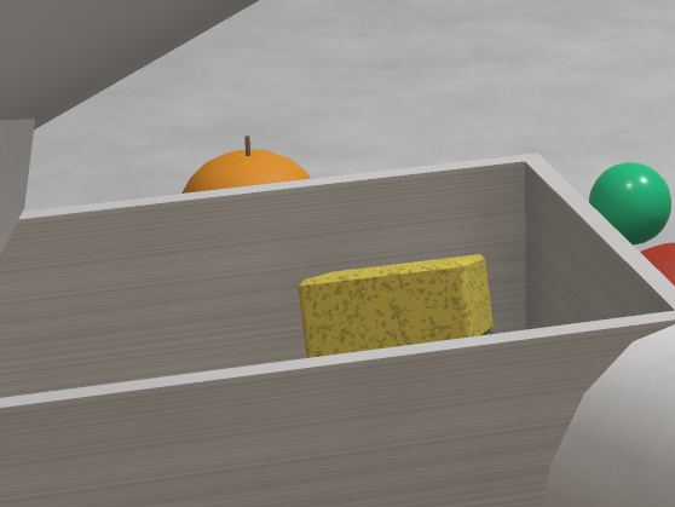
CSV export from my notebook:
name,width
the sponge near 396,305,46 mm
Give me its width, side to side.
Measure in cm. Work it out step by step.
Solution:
Physical size ≈ 4.6 cm (from the question)
Answer: 4.6 cm
